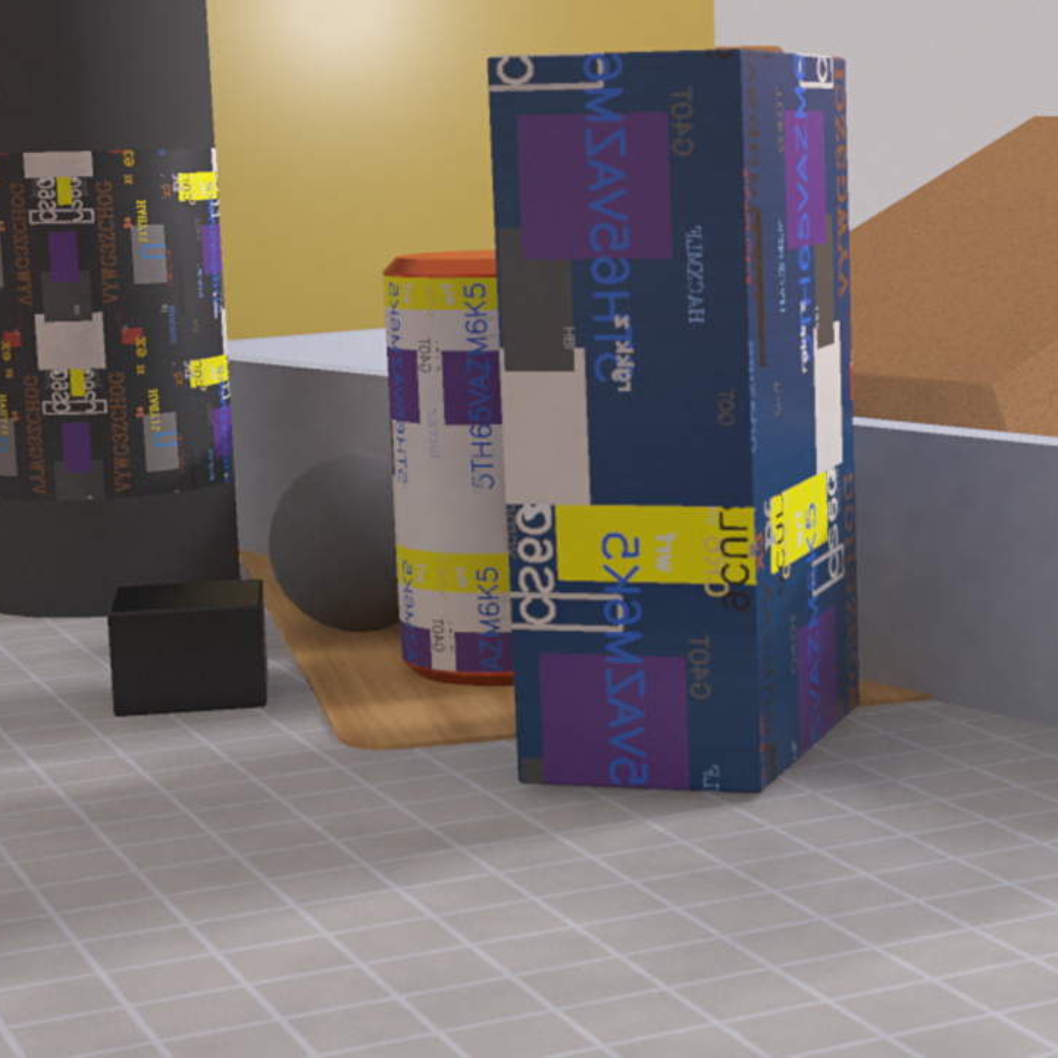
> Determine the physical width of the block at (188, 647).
4.2 centimetres
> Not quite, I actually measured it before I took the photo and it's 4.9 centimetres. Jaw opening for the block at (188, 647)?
4.9 centimetres
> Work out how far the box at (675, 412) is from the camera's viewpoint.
70.2 centimetres
